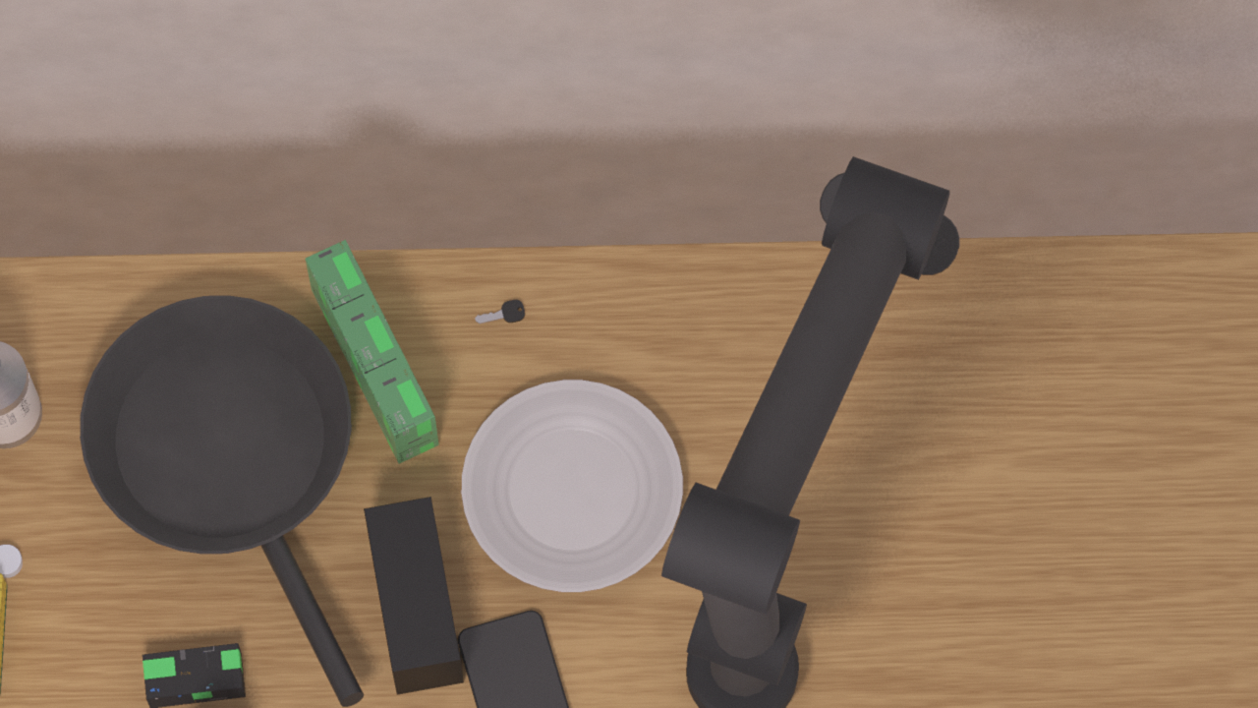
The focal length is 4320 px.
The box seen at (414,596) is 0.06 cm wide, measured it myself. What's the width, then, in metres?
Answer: About 0.06 metres, going by the photo. Is 0.06 cm a typo?
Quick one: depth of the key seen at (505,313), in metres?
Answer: 3.89 metres
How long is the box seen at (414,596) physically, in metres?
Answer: 0.16 metres
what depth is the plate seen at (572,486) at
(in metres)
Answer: 3.84 metres
